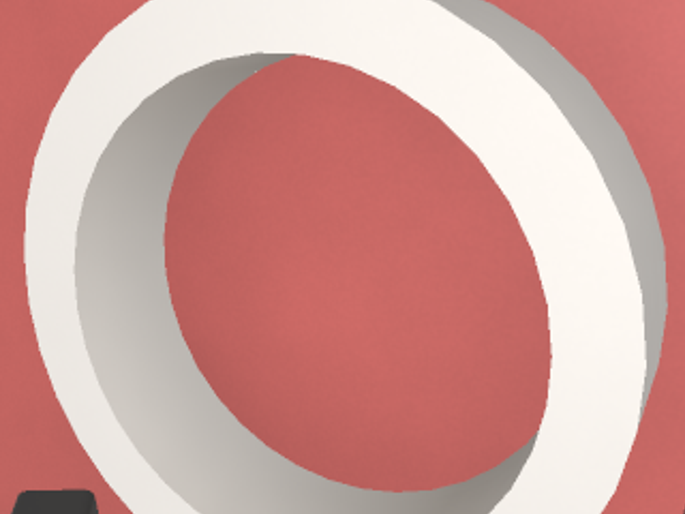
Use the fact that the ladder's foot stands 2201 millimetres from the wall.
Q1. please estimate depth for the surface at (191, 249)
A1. 154 millimetres.

